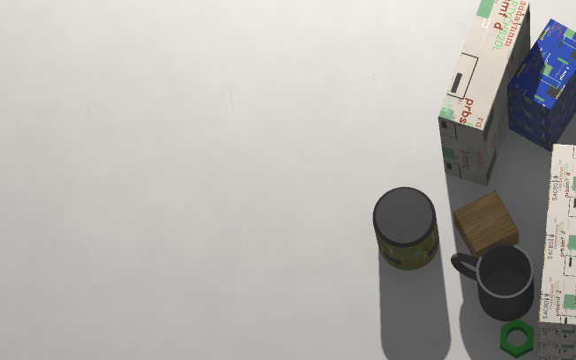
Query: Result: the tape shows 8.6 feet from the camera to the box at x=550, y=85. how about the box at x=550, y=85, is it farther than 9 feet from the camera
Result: No
